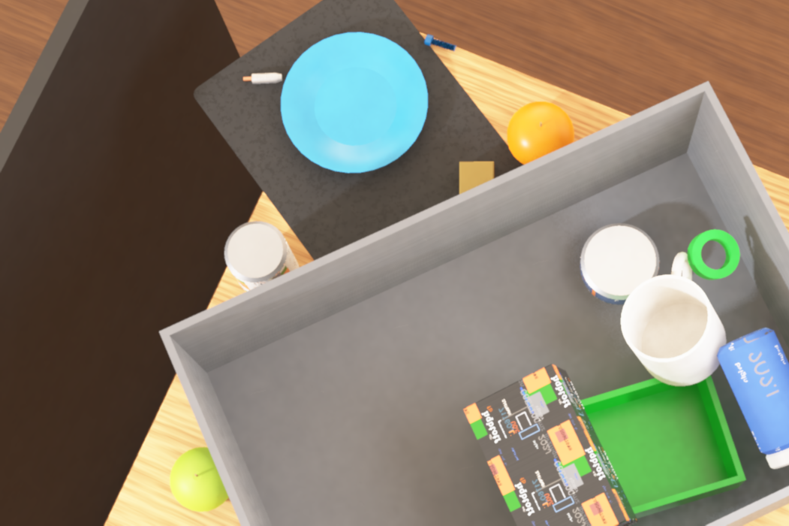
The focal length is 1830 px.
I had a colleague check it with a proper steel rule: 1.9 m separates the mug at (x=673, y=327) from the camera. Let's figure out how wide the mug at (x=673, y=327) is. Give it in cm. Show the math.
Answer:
Distance = 190.0 cm (your figure)
Edges: (630, 346), (711, 306)
Size in pixels = √((711 - 630)² + (346 - 306)²) = 90 px
Actual size = distance · size in pixels / focal length = 190.0 · 90 / 1830 = 9.3 cm
